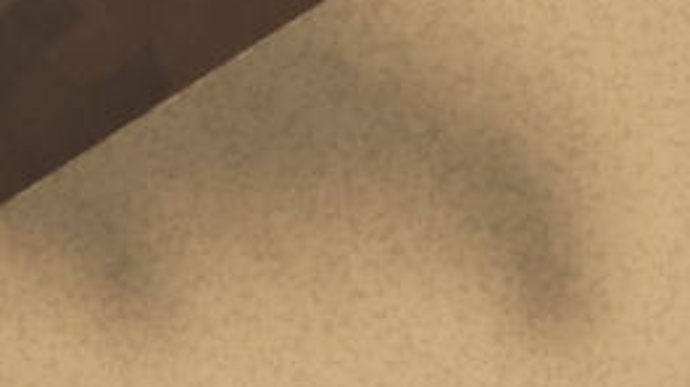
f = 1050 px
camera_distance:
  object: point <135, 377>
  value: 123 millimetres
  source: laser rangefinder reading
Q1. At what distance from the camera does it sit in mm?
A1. 123 millimetres

